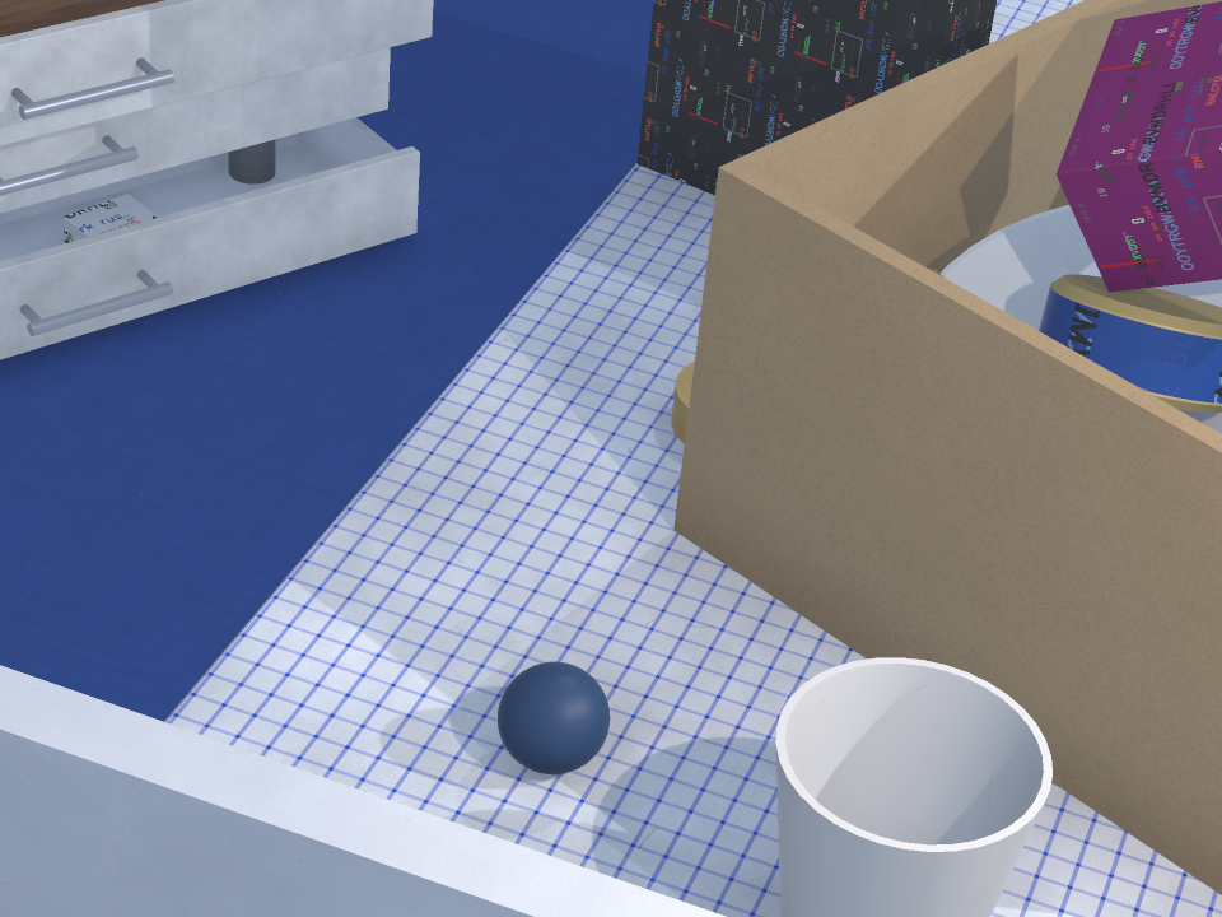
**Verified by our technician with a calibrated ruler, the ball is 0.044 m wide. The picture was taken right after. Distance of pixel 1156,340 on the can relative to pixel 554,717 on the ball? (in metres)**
0.31 m

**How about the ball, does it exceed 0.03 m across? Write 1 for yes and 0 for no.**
1

